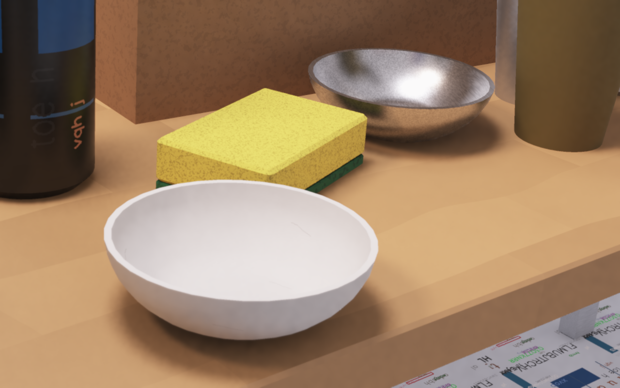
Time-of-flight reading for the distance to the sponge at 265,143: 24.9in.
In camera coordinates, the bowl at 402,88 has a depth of 30.9in.
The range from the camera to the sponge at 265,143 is 24.9in.
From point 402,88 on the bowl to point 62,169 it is 9.9in.
